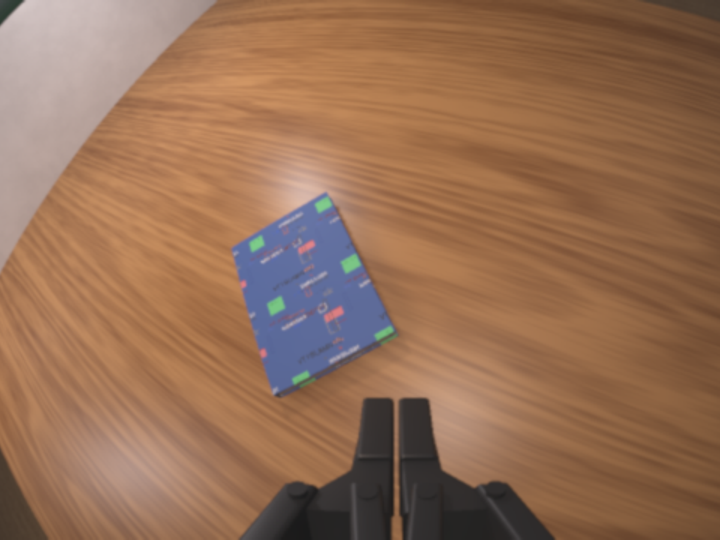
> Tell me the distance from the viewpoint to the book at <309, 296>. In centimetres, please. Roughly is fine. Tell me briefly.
40 centimetres or so.
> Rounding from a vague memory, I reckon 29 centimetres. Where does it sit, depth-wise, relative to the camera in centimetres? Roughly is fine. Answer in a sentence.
It's roughly 40 centimetres from the lens.
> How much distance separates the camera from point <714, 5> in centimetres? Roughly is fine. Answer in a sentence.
The camera is 140 centimetres from point <714, 5>.
